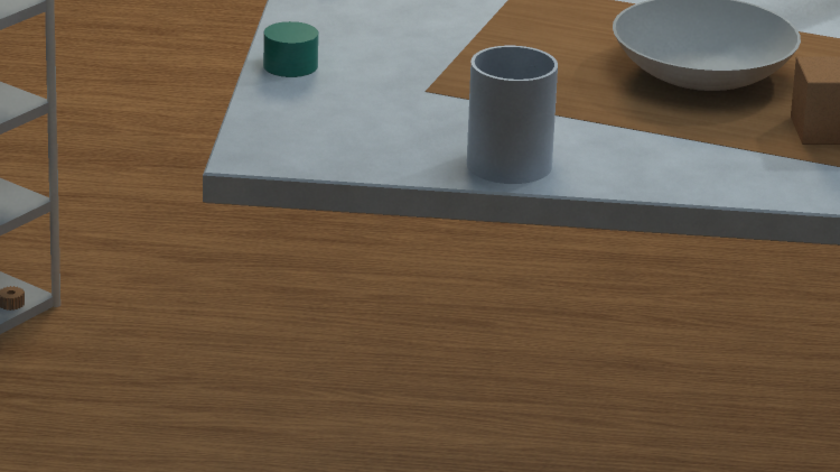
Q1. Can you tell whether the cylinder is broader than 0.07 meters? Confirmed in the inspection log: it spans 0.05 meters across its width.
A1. No

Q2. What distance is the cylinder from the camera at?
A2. About 2.59 meters

